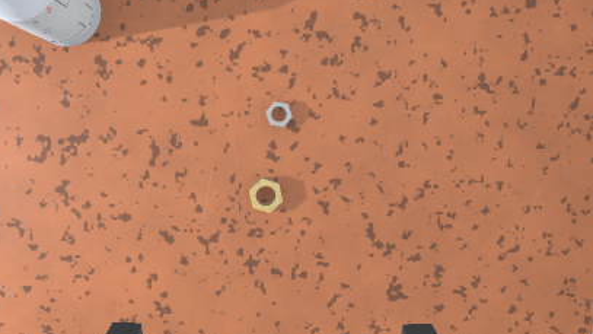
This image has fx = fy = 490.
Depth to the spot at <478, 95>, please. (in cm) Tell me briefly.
That's 43.5 cm.

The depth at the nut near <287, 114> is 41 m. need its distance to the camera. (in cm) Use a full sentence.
It looks closer to 41 cm, so I'd double-check that 41 m.

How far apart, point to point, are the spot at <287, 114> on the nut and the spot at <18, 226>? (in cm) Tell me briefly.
approx 24.7 cm

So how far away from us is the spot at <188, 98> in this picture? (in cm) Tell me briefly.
Estimated at 41.2 cm.

